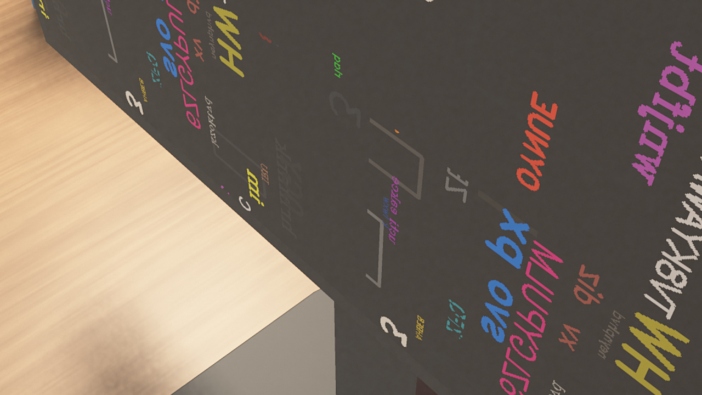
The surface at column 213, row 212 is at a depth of 62.8 centimetres.
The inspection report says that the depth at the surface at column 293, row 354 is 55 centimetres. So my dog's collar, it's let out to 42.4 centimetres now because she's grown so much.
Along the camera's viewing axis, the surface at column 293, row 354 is 55 centimetres out.
